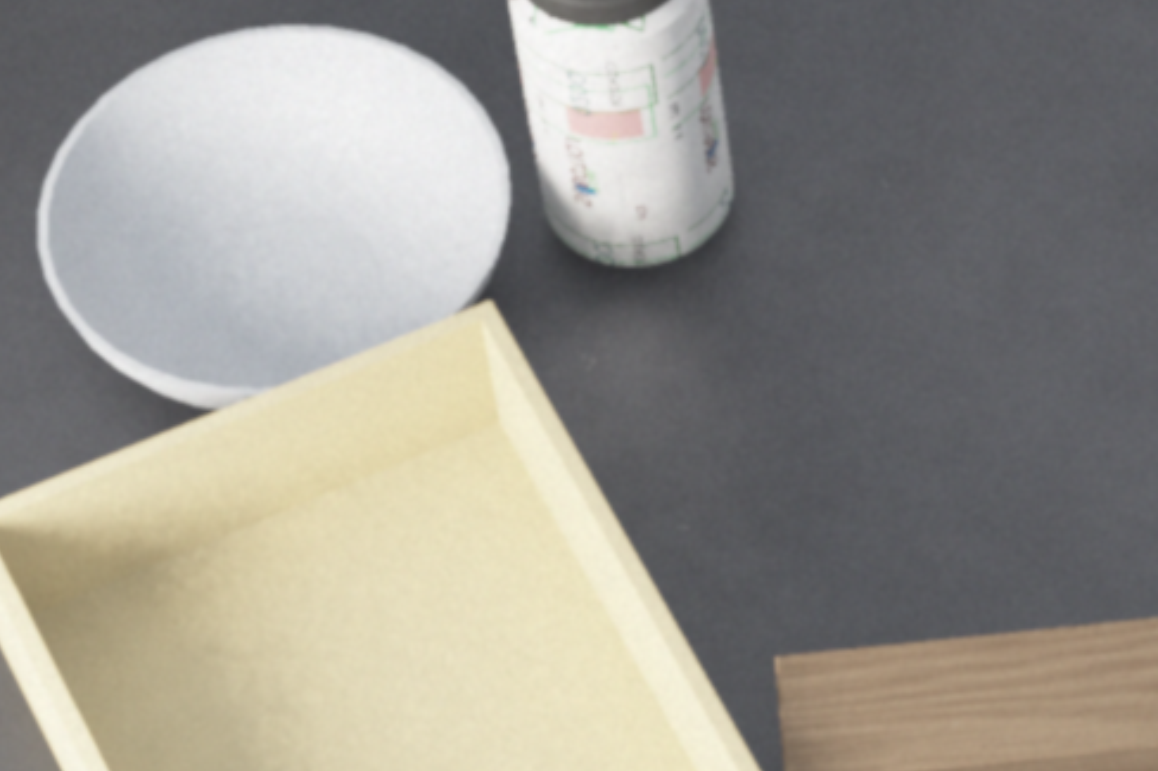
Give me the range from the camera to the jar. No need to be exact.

Approximately 2.5 meters.

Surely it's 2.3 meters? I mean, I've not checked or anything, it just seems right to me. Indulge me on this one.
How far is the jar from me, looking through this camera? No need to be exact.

2.5 meters.

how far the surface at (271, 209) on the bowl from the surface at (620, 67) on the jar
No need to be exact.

Close to 0.2 meters.

